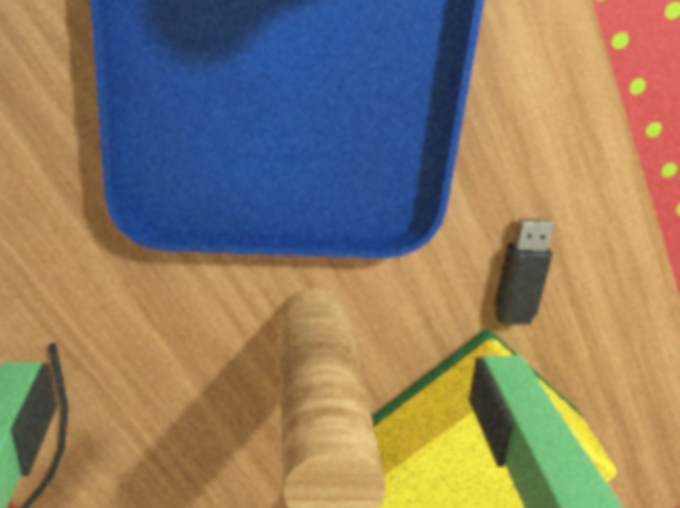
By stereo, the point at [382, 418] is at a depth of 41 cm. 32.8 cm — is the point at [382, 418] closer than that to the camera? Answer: no
